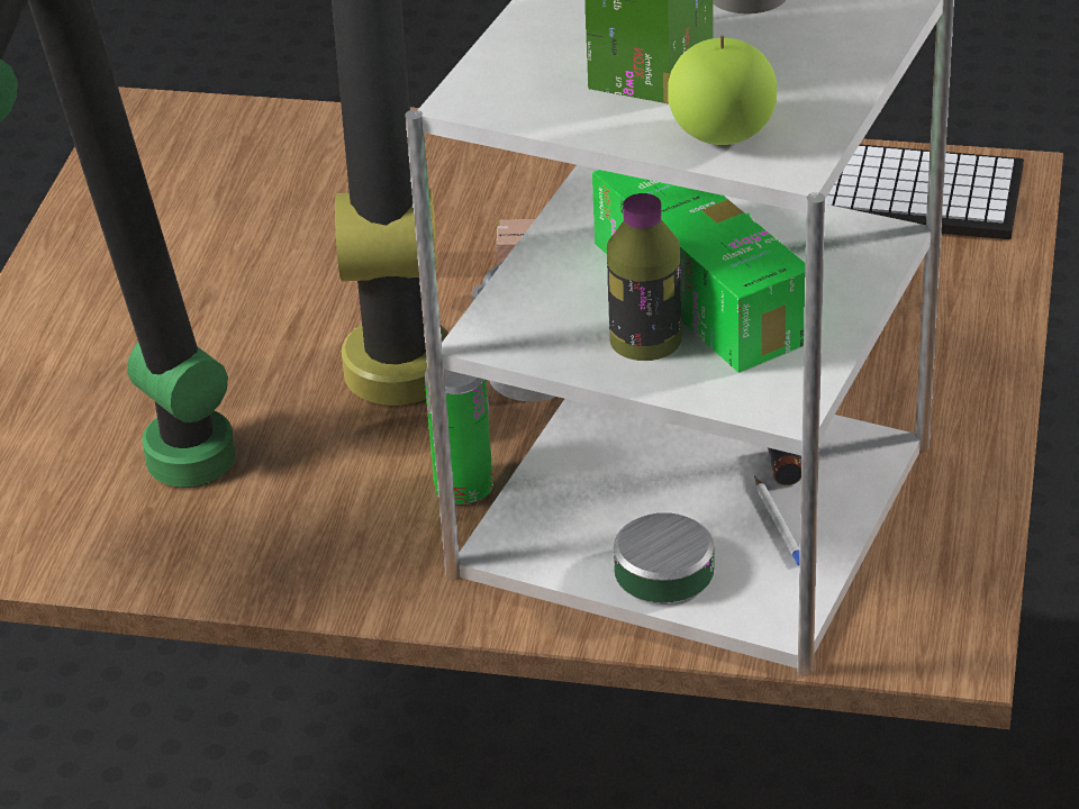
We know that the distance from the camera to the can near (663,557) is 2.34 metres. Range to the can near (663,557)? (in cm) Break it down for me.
Depth = 234.0 cm (from the question)
There's nothing to calculate: the depth is 234.0 cm.
